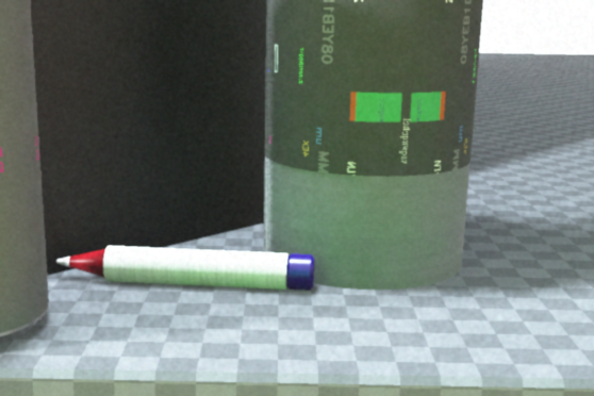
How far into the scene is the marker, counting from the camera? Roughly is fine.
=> 30 centimeters.
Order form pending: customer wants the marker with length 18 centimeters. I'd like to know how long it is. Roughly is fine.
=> 9 centimeters.
